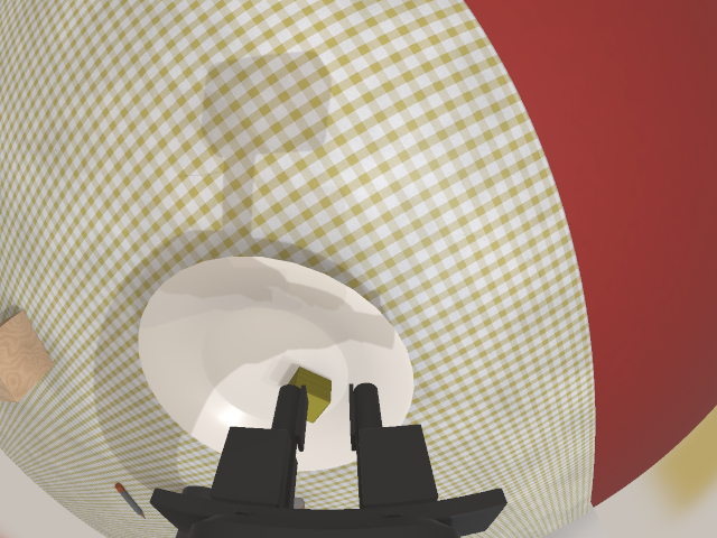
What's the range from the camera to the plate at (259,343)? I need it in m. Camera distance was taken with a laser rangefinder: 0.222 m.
0.222
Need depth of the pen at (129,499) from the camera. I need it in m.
0.352
